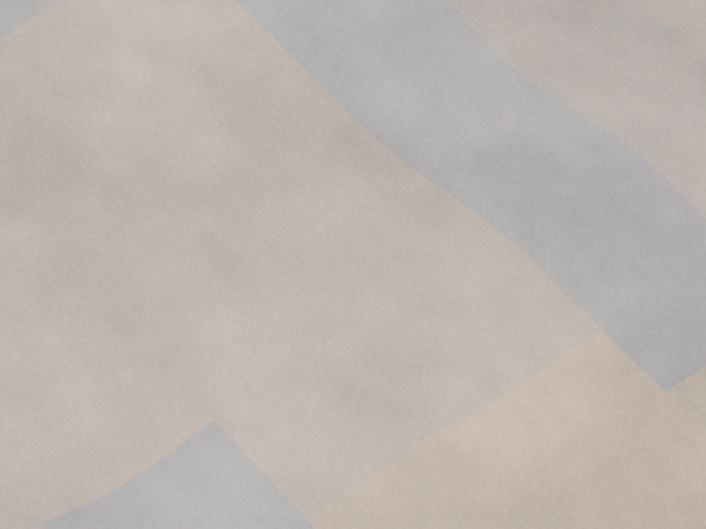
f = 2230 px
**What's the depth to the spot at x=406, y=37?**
54.7 centimeters.

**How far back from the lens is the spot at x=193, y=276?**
49.1 centimeters.

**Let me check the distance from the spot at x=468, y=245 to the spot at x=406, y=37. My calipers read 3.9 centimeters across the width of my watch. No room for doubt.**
6.6 centimeters.

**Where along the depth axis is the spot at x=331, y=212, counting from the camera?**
50.8 centimeters.

